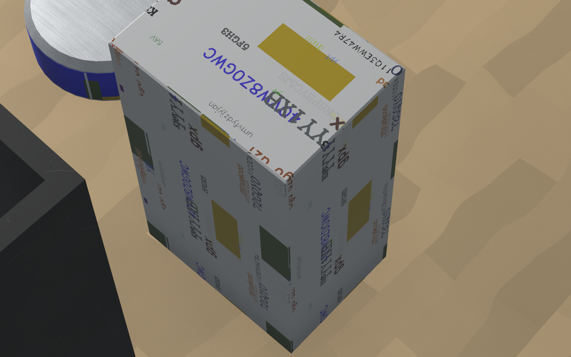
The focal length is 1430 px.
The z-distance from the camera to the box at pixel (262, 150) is 53.8 centimeters.
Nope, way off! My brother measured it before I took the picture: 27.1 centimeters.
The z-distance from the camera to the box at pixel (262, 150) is 27.1 centimeters.
